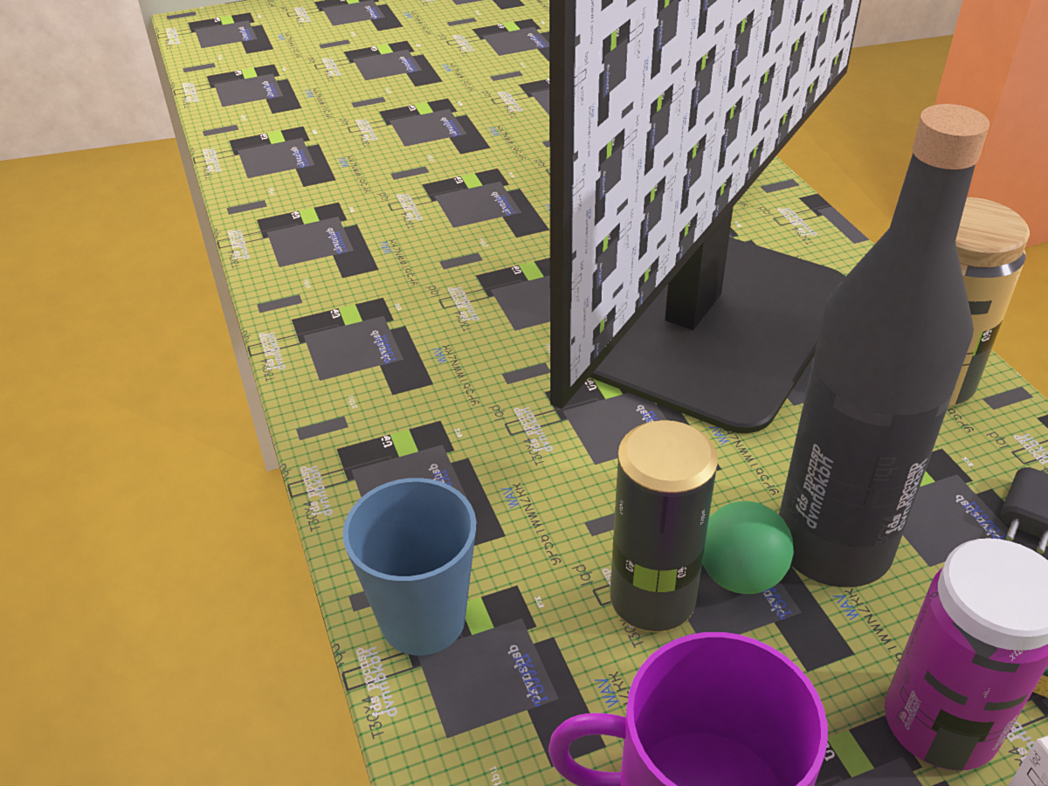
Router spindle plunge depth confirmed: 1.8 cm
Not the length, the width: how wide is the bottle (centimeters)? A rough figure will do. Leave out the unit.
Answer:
7
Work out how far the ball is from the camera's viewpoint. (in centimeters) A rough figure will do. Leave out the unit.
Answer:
61
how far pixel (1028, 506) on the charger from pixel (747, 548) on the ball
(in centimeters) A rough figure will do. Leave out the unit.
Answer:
20
